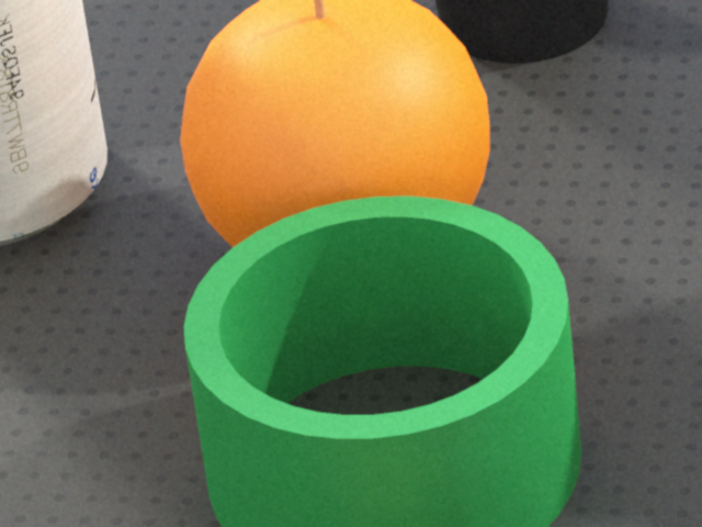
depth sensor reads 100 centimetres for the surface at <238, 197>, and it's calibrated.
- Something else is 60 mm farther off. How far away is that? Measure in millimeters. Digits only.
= 1060
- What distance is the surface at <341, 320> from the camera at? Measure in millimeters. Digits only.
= 996
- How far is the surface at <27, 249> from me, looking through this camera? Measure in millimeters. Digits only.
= 1058
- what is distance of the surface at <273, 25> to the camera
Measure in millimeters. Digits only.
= 1005
